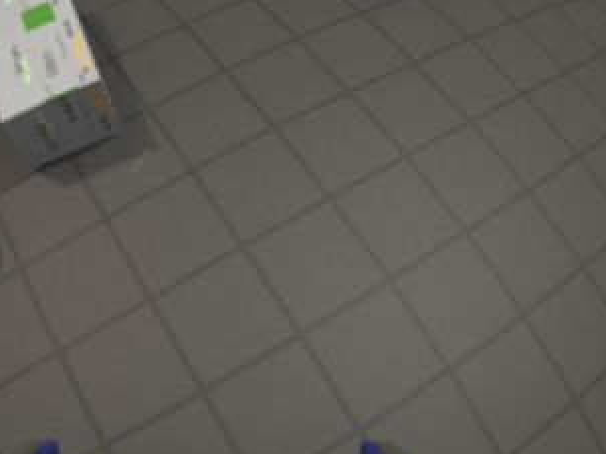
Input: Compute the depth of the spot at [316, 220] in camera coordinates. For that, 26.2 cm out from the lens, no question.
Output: 26.2 cm
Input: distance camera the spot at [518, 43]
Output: about 33.4 cm
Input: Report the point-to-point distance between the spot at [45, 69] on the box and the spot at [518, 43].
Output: about 29.6 cm
